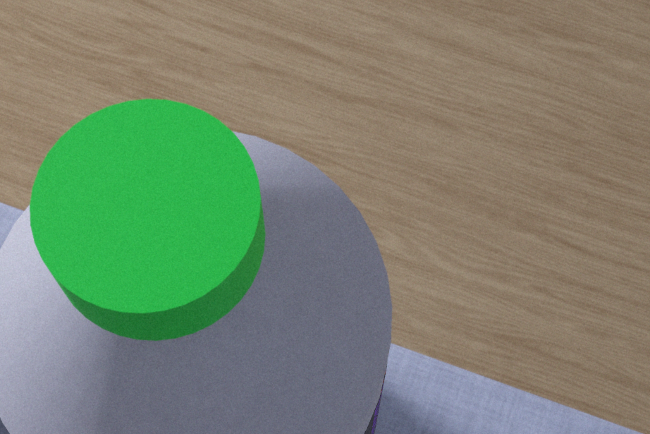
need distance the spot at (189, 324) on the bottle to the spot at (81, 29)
~1180 mm.
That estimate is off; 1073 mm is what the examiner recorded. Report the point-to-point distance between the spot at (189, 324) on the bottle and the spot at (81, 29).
1073 mm.
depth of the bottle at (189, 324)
~146 mm.
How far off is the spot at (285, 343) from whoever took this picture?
~164 mm.
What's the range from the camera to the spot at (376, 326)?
~182 mm.
